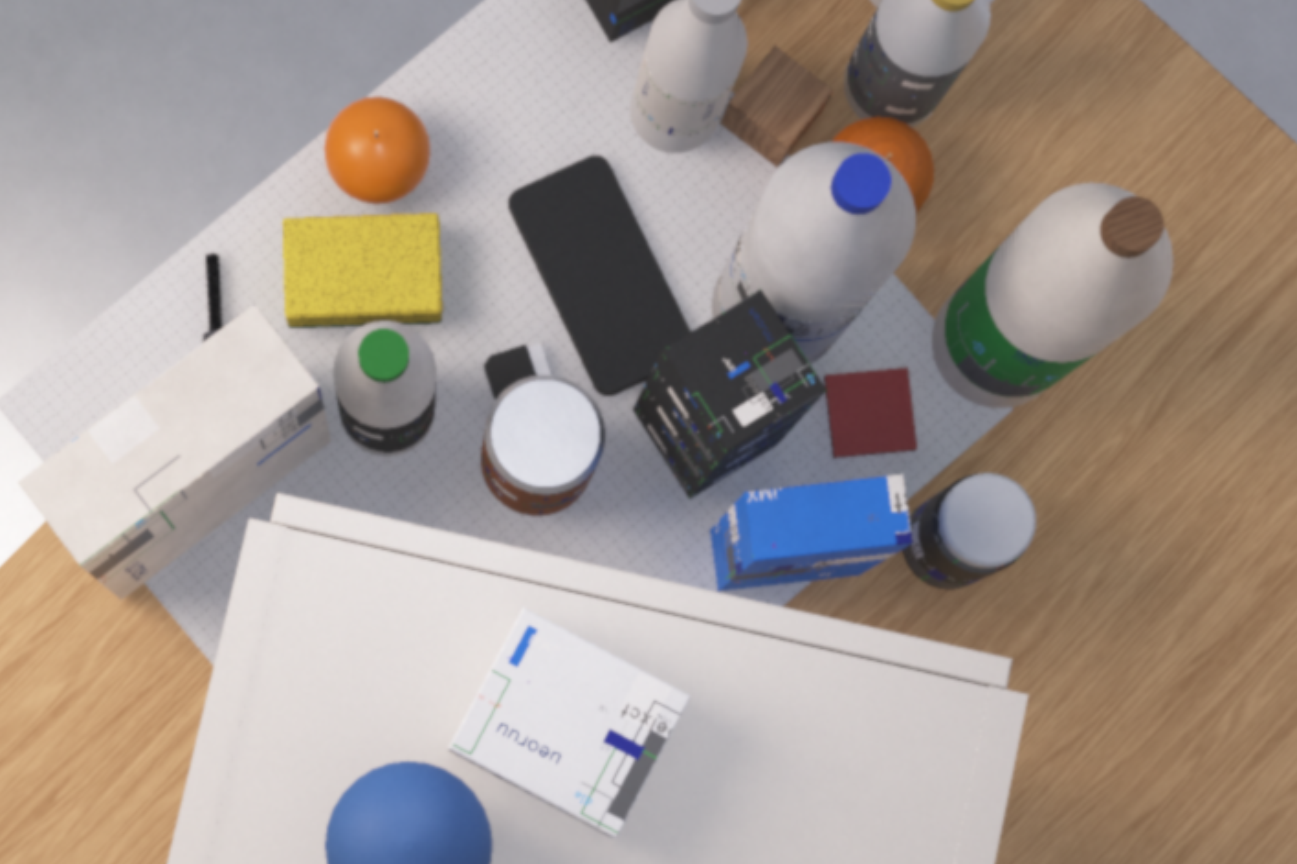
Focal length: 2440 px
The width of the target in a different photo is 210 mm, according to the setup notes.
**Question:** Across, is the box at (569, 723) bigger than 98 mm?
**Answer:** nope

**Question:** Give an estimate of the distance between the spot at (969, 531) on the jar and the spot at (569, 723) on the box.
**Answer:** around 485 mm

